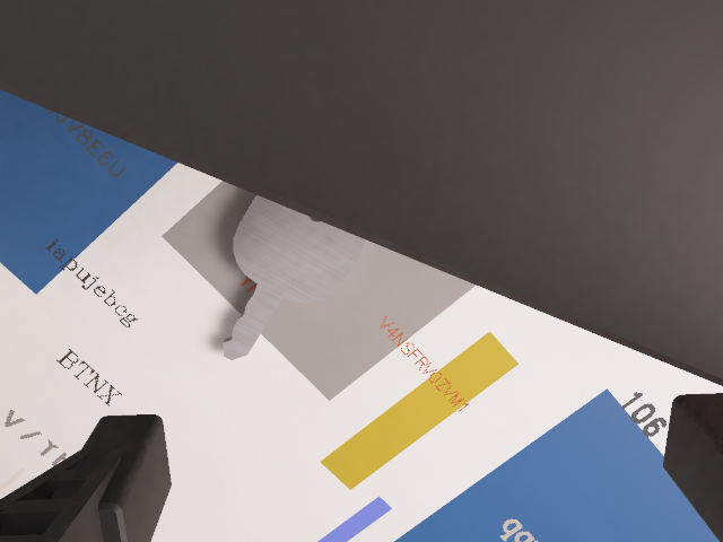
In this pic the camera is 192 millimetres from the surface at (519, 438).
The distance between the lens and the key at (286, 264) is 169 millimetres.
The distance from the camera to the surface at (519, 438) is 192 millimetres.
